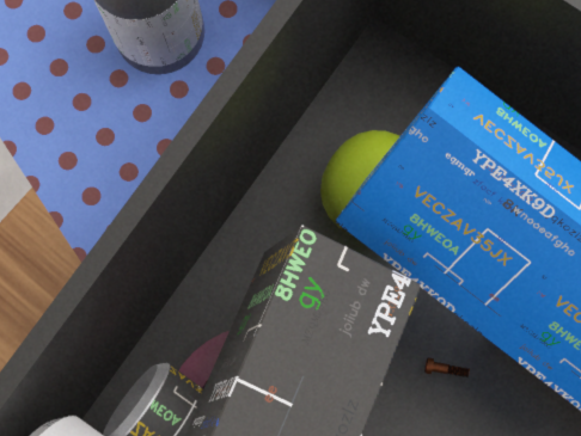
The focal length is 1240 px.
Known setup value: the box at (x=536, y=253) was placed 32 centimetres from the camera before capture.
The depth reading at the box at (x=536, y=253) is 32 centimetres.
